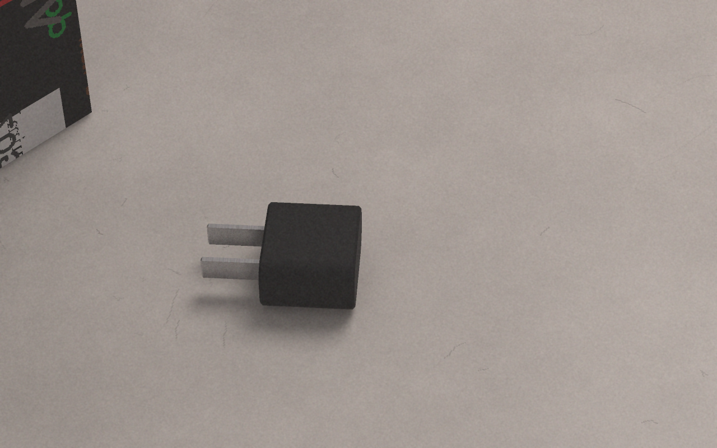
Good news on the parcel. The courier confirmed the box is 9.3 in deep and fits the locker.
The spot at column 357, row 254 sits 17.8 in from the camera.
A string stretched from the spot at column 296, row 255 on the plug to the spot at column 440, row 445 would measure 2.5 in.
